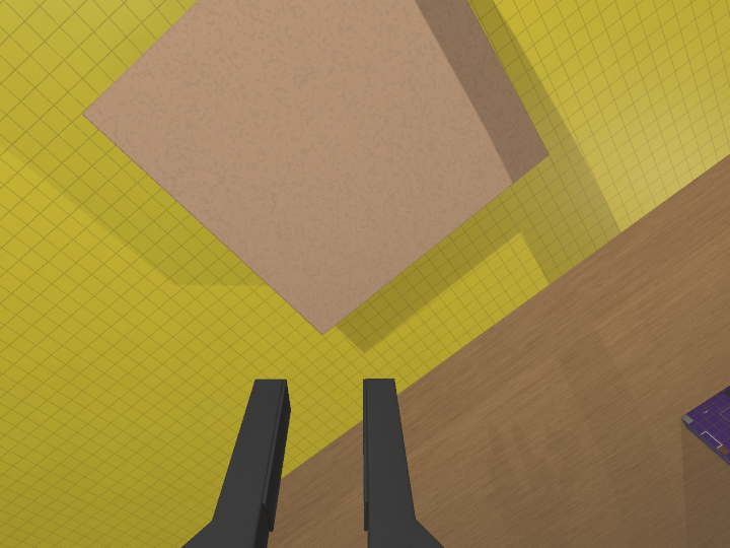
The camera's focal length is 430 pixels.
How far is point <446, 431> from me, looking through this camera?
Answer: 1.764 m
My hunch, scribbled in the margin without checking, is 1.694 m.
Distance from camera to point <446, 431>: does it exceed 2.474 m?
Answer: no
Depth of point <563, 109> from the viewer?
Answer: 0.37 m
